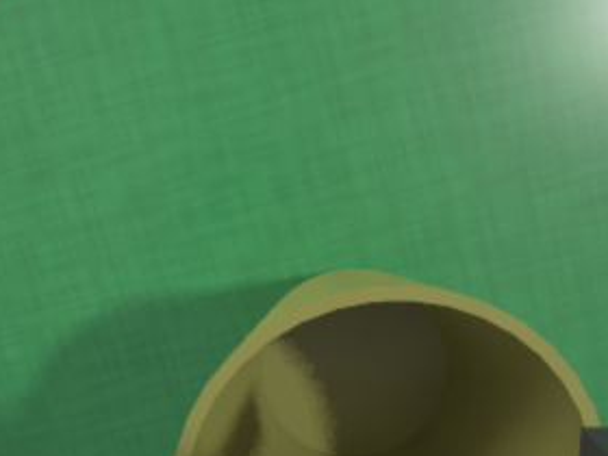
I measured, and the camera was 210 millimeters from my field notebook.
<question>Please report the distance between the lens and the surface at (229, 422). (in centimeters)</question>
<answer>17.7 cm</answer>
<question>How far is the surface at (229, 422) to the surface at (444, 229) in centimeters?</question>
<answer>8.9 cm</answer>
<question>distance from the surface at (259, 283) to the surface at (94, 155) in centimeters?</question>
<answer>6.3 cm</answer>
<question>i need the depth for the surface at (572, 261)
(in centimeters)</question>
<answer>21.9 cm</answer>
